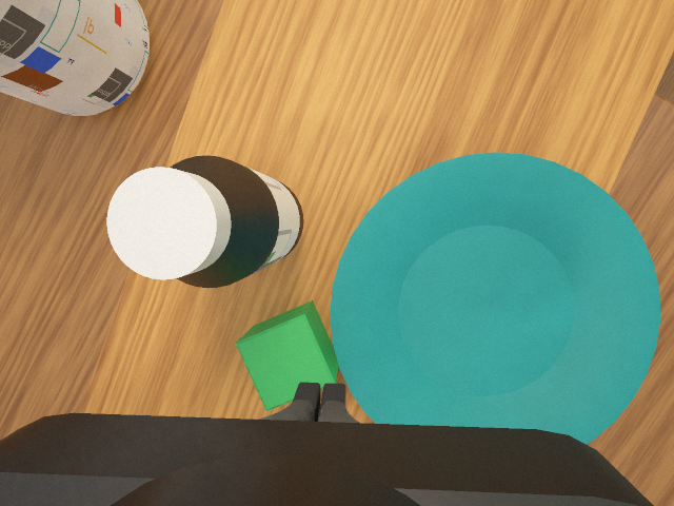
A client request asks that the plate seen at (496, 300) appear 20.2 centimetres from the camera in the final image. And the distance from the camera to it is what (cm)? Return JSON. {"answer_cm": 22.4}
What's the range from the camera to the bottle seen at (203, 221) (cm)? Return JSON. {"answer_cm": 11.7}
